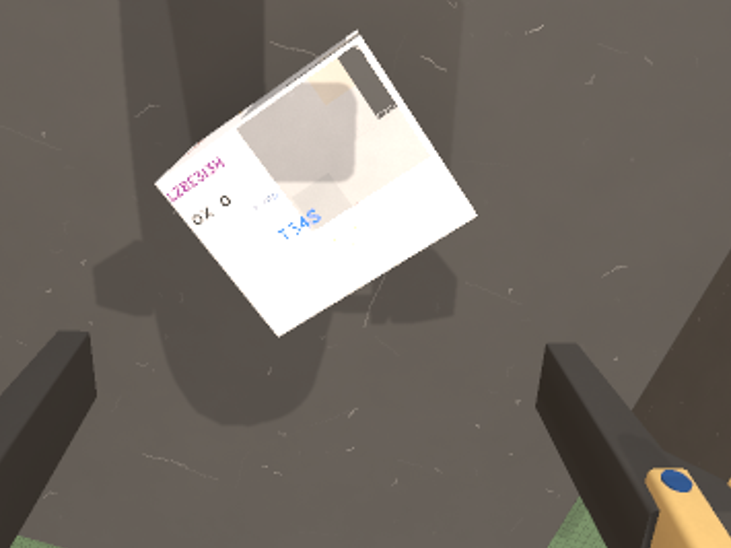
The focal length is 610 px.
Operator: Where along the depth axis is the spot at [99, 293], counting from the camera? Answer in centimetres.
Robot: 36.5
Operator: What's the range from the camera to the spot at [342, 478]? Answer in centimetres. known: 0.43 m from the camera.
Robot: 43
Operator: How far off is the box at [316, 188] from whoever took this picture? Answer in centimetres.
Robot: 26.7
